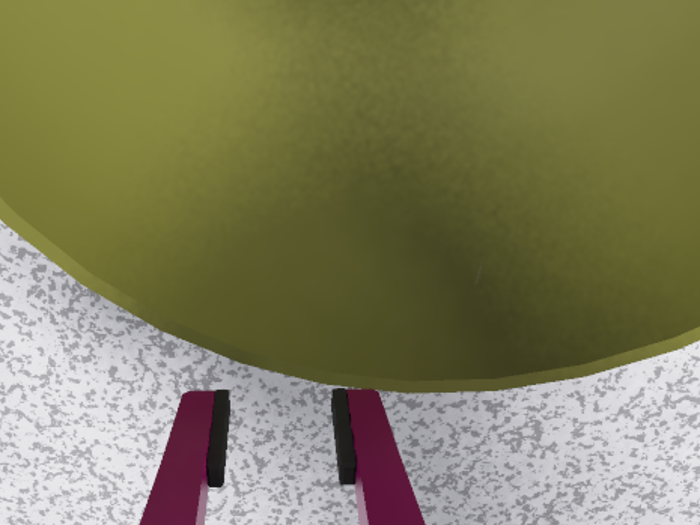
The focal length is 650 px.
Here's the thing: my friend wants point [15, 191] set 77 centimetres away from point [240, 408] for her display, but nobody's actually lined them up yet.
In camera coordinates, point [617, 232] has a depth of 13.3 centimetres.
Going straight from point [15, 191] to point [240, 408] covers 9.8 centimetres.
